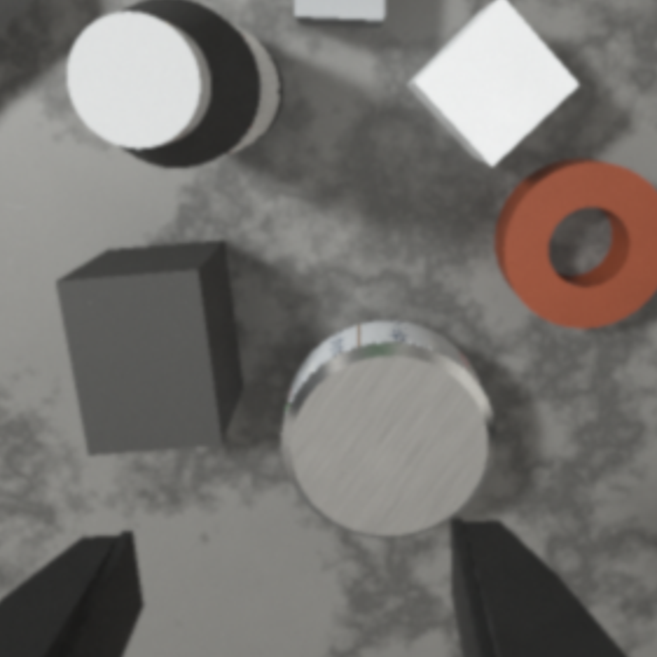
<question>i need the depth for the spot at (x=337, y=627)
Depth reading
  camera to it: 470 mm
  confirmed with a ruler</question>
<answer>470 mm</answer>
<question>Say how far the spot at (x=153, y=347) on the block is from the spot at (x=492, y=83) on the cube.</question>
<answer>Roughly 201 mm</answer>
